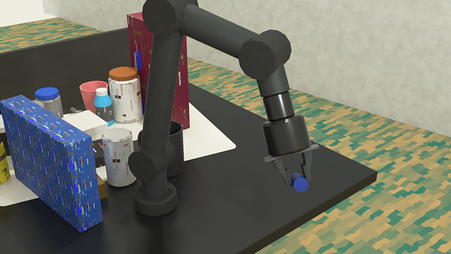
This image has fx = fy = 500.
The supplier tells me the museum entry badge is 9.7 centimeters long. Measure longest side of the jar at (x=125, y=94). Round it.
Probably 16 centimeters.
